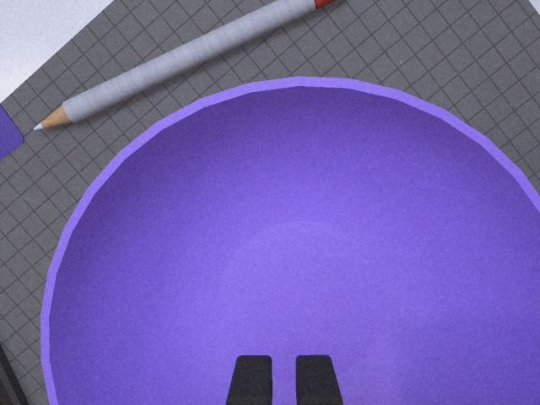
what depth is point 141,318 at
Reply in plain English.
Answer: Around 19.1 centimetres.
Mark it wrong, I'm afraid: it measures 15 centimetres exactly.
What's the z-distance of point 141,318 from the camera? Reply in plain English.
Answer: You said it's 15 centimetres.
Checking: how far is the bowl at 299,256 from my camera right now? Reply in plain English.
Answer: 15.8 centimetres.
